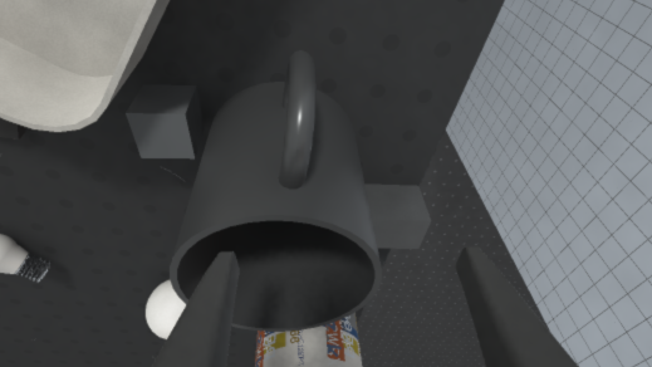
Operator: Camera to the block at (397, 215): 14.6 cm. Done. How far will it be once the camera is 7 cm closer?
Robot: 7.6 cm.
